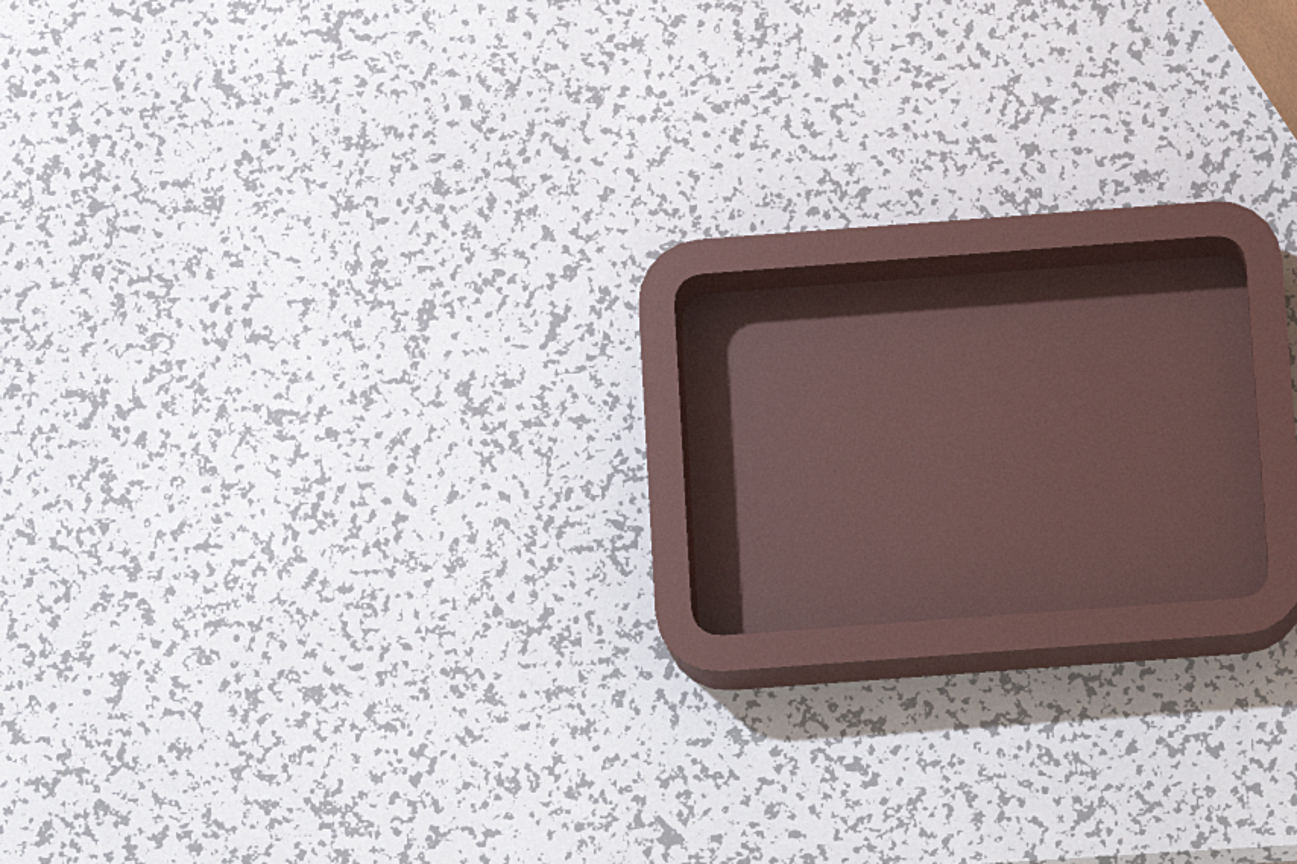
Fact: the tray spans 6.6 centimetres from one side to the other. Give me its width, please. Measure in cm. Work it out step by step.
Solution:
Actual span = 6.6 cm (as stated)
Answer: 6.6 cm
